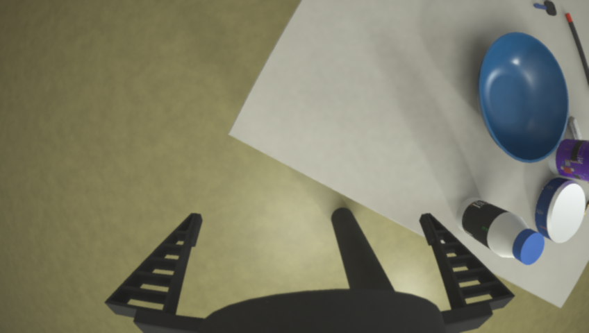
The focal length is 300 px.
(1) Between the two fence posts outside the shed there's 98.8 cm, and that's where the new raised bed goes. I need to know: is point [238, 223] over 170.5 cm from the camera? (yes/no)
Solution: no
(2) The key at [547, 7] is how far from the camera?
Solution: I'd estimate 26.8 cm.
